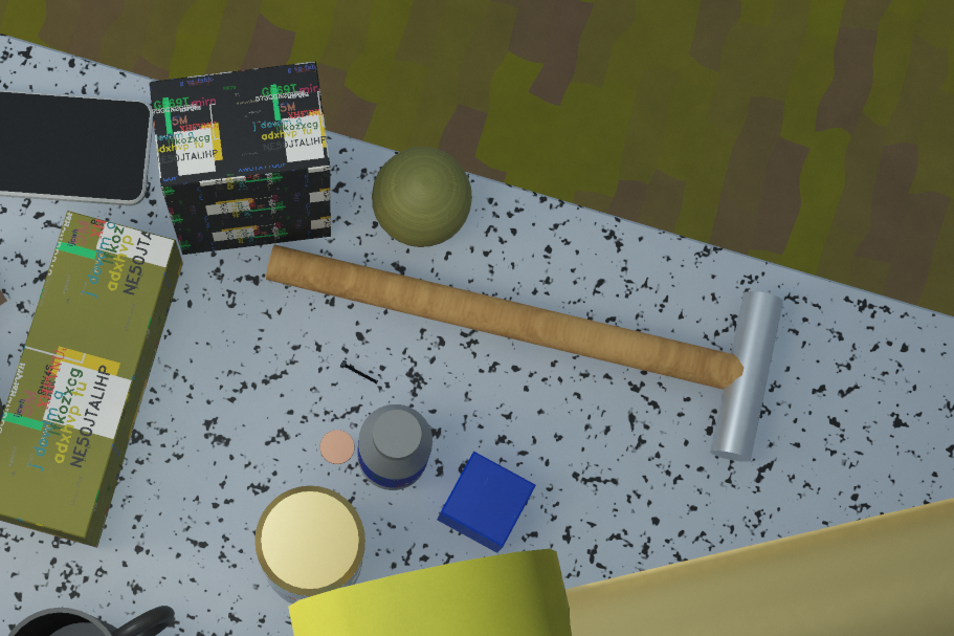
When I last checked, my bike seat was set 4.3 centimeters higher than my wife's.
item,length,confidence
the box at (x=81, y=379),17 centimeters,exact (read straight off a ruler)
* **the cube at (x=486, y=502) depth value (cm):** 100.6
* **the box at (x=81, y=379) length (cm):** 17
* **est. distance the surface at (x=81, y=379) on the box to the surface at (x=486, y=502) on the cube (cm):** 22.6
